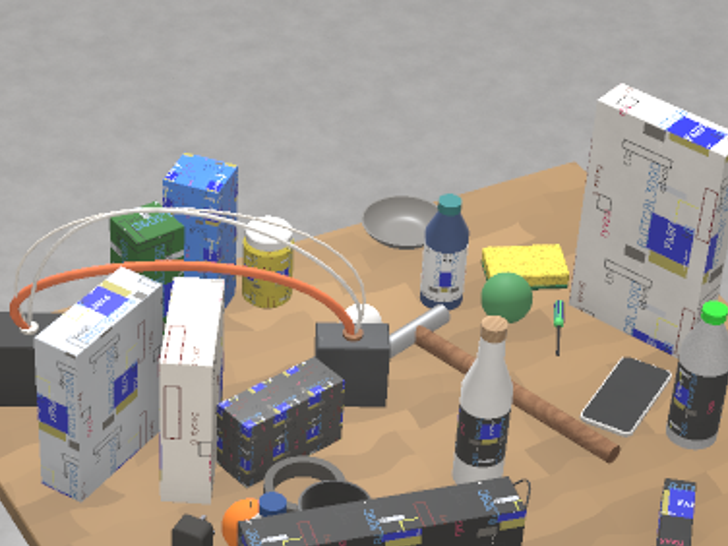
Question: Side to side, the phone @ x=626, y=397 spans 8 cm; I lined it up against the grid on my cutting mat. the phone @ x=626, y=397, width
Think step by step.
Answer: Real span = 8.0 cm (your figure)
There's nothing to calculate: the width is 8.0 cm.
